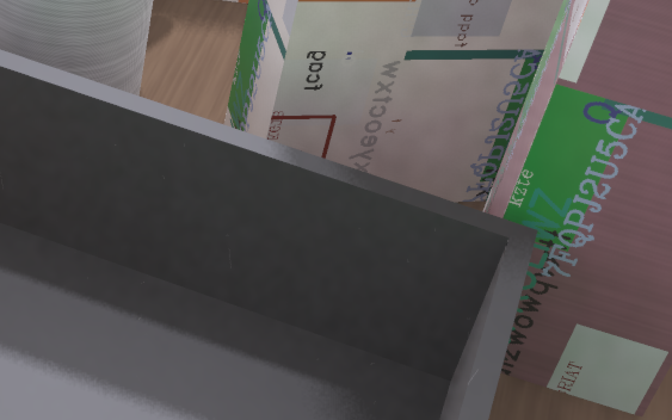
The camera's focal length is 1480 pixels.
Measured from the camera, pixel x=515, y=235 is 19 inches away.
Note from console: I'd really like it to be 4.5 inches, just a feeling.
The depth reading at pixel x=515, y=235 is 19 inches.
